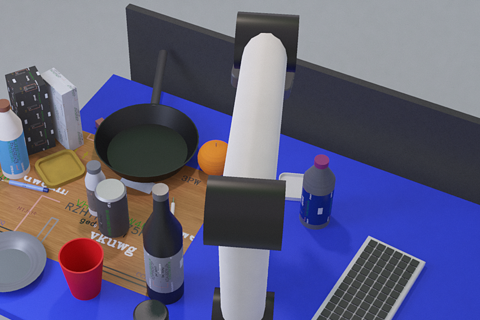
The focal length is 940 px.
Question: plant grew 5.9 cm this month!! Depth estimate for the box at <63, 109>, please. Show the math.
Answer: Actual size ≈ 19.4 cm
Edges: (55, 69), (73, 149)
Size in pixels = √((73 − 55)² + (149 − 69)²) = 82 px
Distance = focal length × actual size / size in pixels = 940 × 19.4 / 82 = 222.4 cm
